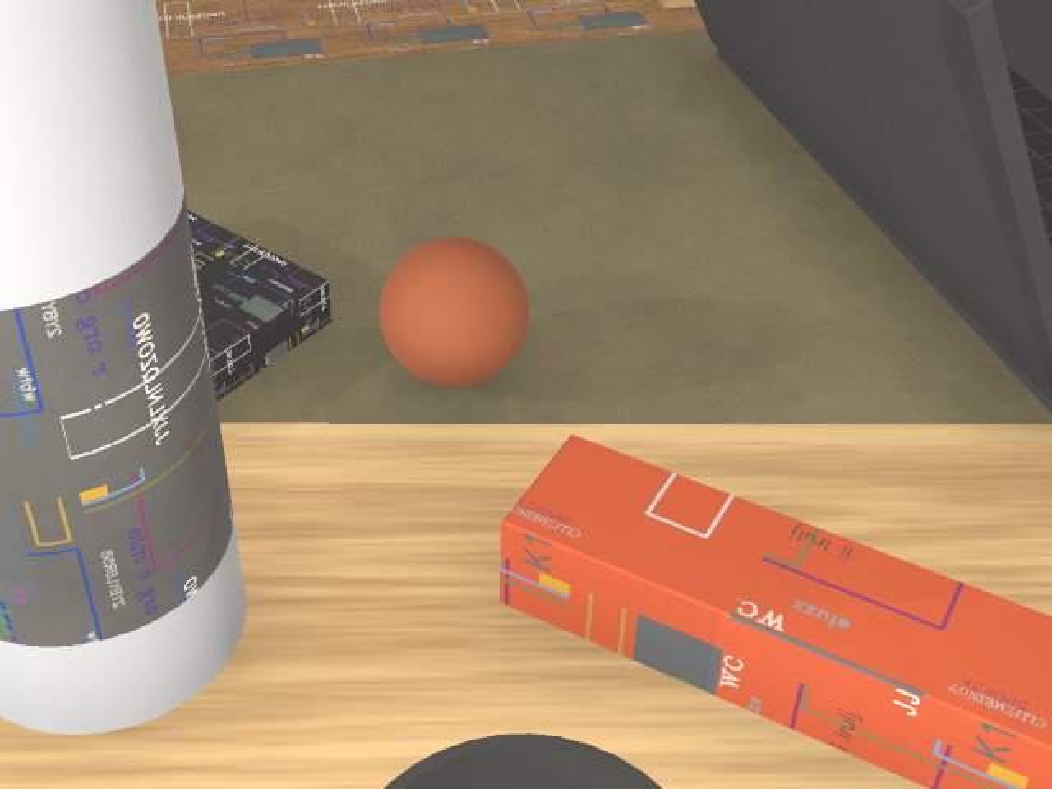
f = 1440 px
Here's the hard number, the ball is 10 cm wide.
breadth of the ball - 10 cm
